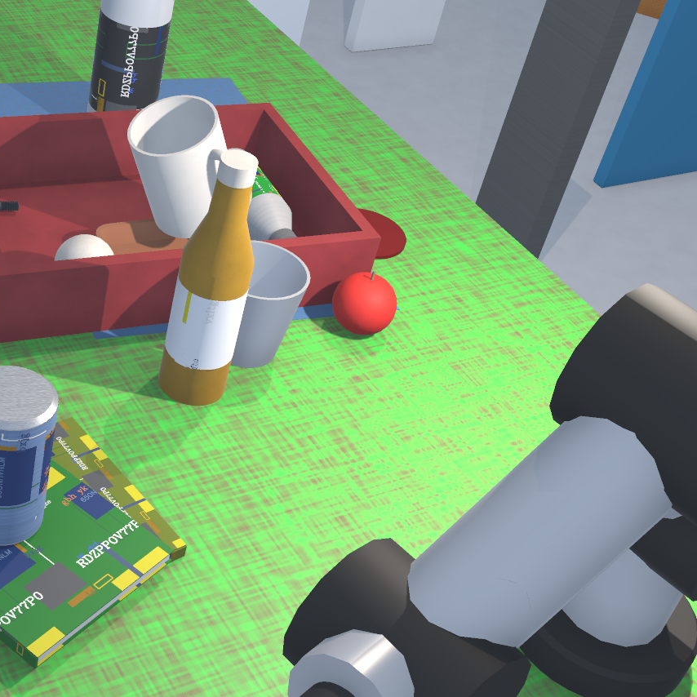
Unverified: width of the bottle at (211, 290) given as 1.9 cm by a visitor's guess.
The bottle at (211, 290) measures 5.9 cm across.
